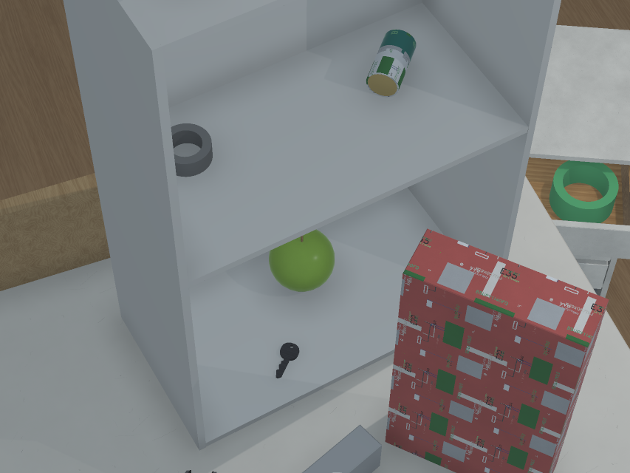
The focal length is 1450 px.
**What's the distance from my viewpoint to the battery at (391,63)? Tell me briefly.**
The battery at (391,63) is at a depth of 1.39 m.

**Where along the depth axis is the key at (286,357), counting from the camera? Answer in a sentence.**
The distance between the lens and the key at (286,357) is 1.58 m.

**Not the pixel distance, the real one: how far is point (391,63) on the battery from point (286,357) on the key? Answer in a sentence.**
The segment joining point (391,63) on the battery and point (286,357) on the key has a length of 0.37 m.

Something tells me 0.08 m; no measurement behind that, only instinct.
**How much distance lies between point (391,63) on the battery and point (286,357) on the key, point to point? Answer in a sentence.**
A straight line from point (391,63) on the battery to point (286,357) on the key would be 0.37 m long.

